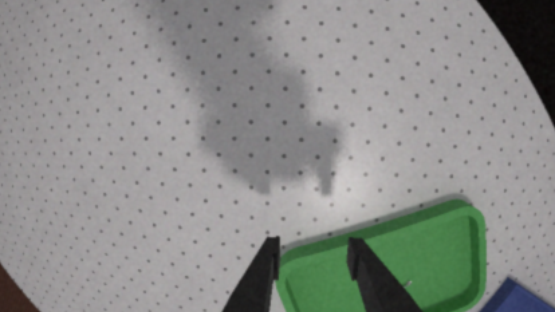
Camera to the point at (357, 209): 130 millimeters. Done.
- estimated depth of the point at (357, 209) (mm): 130
